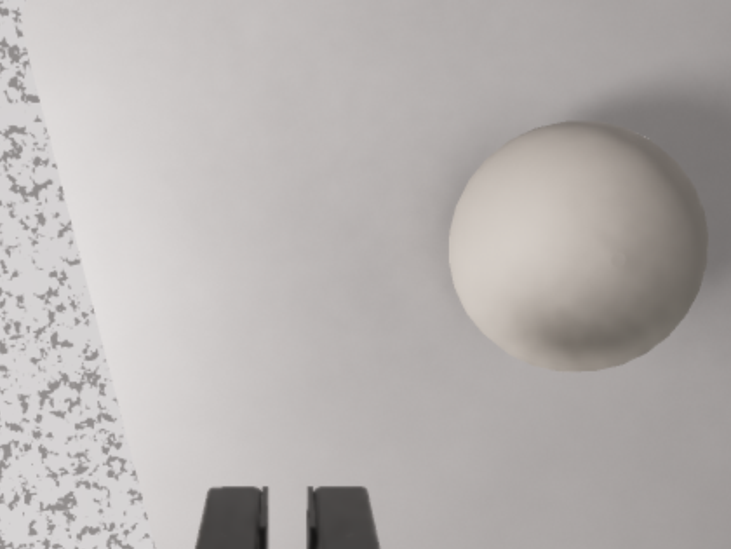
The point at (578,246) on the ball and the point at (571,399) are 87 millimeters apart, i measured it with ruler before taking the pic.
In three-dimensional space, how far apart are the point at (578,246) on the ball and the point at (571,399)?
87 millimeters
